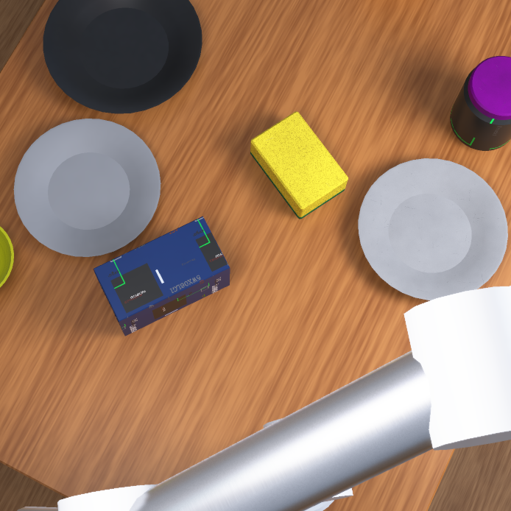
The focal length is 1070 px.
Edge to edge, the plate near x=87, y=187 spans 169 millimeters.
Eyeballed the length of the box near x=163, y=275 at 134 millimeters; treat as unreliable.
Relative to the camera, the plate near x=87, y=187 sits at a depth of 1256 millimeters.
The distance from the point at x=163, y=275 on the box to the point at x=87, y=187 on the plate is 175 millimeters.
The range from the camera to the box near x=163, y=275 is 1150 millimeters.
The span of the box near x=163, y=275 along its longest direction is 132 millimeters.
